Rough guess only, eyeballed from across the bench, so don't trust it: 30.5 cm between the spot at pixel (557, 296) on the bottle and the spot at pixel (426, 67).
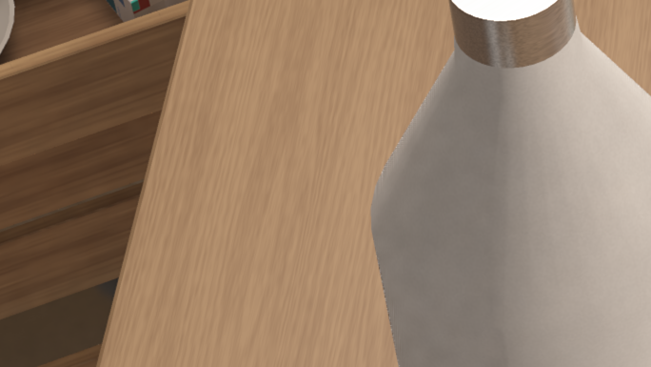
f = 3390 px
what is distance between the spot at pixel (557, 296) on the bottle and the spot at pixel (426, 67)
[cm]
41.5 centimetres

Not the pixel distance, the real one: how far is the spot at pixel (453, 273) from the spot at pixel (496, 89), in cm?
5.1 centimetres

